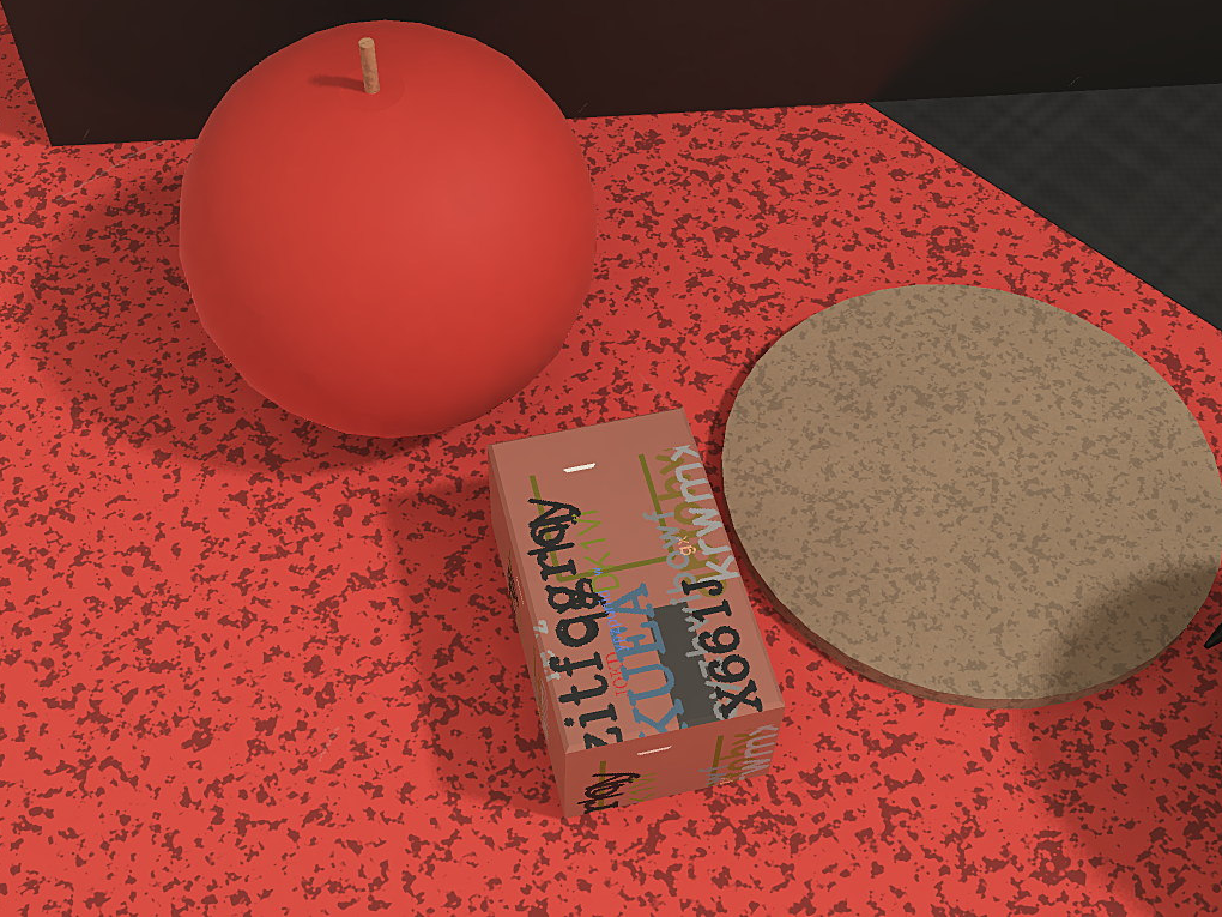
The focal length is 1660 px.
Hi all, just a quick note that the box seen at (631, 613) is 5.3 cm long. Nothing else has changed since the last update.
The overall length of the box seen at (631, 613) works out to 5.3 cm.
